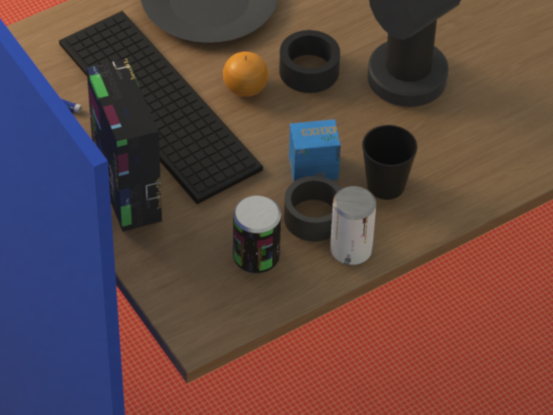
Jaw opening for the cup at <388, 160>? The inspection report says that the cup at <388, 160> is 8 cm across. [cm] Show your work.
Physical size = 8.0 cm (your figure)
No estimate is needed, so the answer is 8.0 cm.
